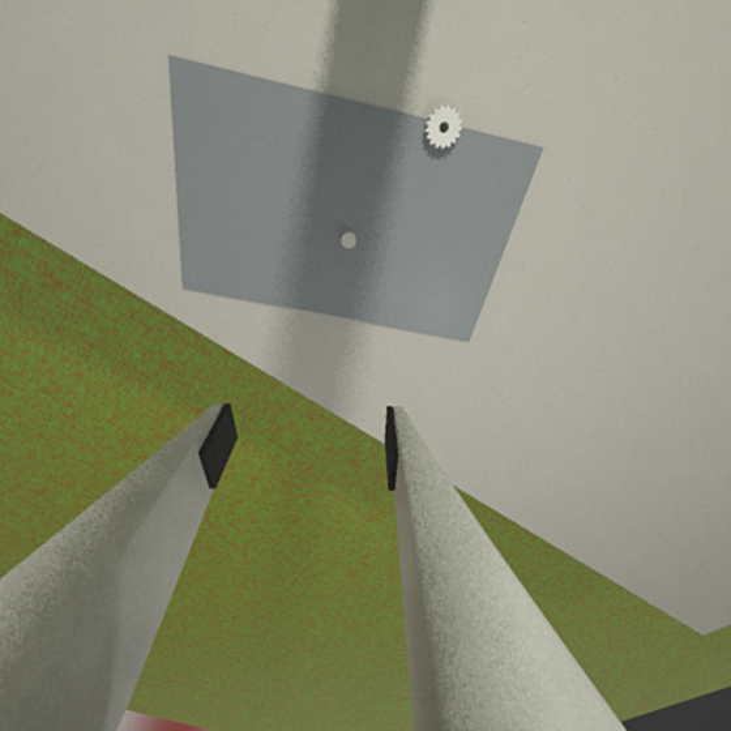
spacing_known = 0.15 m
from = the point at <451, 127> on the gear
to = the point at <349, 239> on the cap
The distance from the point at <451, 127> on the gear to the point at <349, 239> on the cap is 0.15 m.
